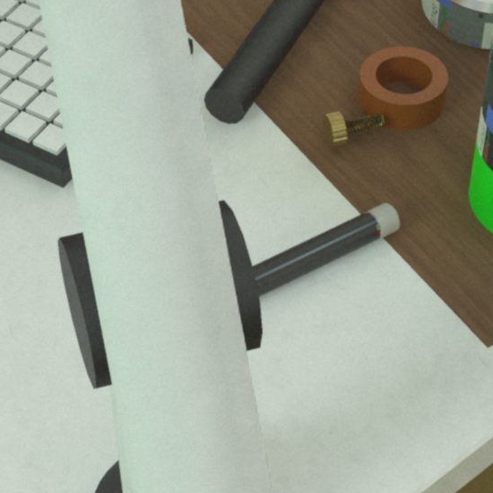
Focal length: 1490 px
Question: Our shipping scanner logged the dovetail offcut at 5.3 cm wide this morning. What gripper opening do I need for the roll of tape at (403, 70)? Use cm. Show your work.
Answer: Depth ≈ 82.7 cm
Opposite edges: (359, 85), (446, 91)
Apparent span = √((446 - 359)² + (91 - 85)²) = 87 px
True span = depth × apparent span / focal length = 82.7 × 87 / 1490 = 4.8 cm
